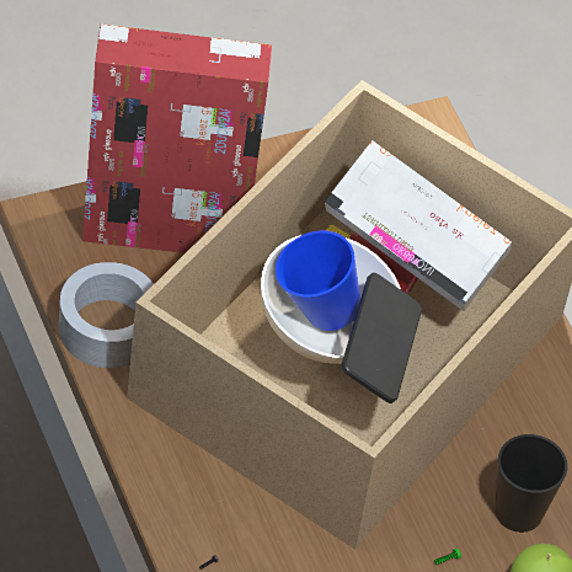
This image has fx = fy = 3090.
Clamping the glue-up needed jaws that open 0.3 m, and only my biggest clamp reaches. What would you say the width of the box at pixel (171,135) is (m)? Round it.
The width of the box at pixel (171,135) is 0.2 m.
